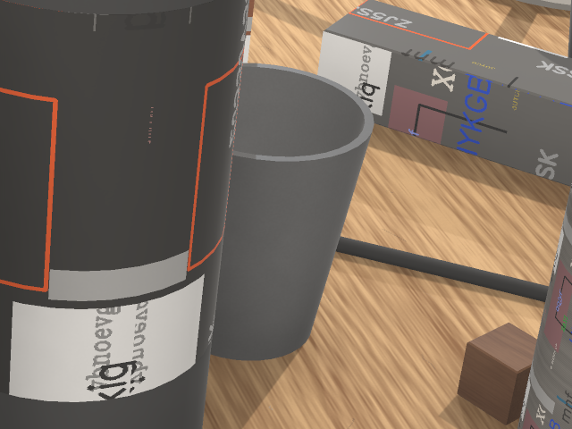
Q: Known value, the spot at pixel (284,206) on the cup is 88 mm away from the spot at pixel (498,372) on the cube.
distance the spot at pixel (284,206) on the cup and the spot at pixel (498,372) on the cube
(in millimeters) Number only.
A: 88
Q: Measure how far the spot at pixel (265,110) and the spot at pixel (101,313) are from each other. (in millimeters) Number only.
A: 147
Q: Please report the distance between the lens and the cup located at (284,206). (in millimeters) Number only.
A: 534
